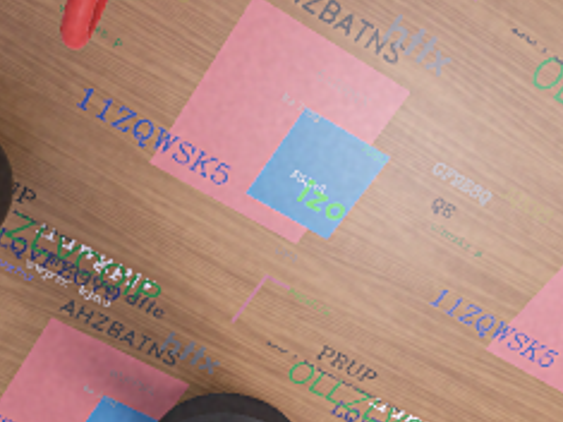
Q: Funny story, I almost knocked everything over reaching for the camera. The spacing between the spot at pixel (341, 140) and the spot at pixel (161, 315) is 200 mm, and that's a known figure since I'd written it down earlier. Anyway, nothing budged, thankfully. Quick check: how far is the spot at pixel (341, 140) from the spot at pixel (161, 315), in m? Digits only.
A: 0.2
